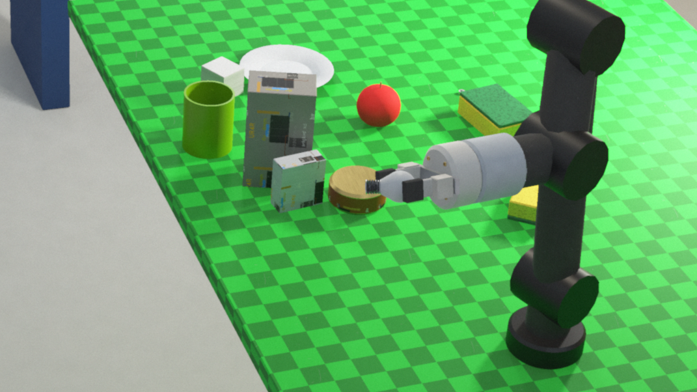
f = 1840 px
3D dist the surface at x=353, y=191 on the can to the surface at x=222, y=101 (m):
0.27
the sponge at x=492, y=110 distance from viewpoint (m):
2.84
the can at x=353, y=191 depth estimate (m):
2.63
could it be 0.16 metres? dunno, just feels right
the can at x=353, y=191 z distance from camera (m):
2.63
